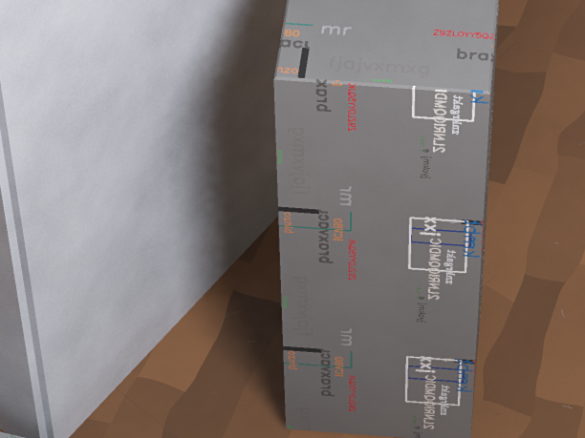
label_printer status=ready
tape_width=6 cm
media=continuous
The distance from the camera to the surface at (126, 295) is 94 cm.
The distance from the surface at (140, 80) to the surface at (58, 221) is 6 cm.
